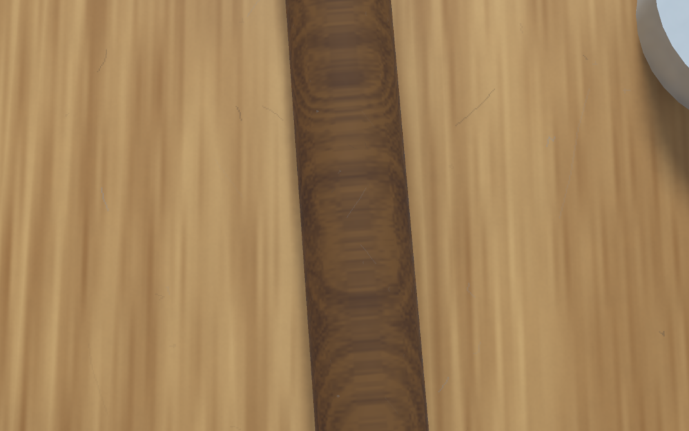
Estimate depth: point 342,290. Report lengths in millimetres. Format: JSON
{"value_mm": 252}
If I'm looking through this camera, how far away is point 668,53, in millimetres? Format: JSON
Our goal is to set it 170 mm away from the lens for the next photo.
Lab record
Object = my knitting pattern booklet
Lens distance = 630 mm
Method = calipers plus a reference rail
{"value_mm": 271}
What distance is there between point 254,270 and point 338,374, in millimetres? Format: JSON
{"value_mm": 41}
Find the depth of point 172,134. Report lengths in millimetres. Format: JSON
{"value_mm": 284}
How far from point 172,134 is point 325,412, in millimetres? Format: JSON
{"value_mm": 80}
